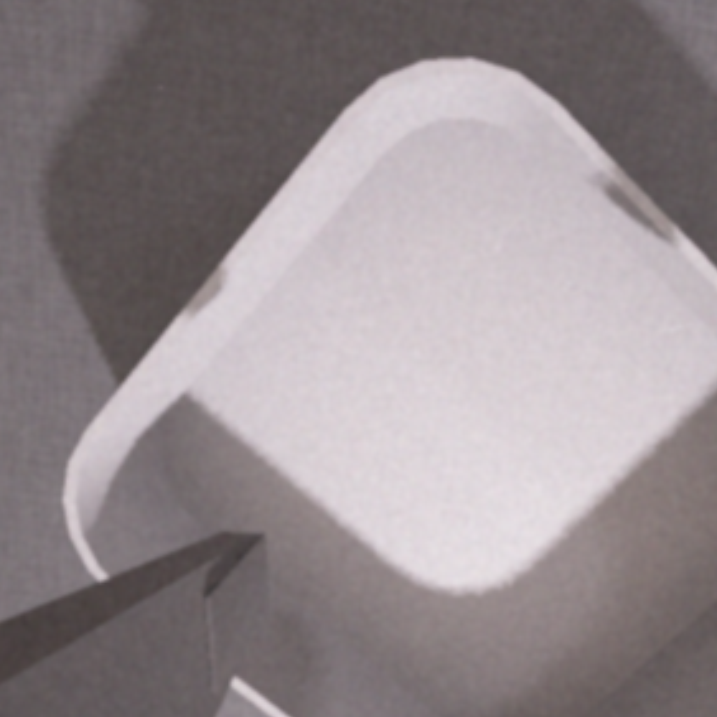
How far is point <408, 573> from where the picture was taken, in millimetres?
194
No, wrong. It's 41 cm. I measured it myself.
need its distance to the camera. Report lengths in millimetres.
410
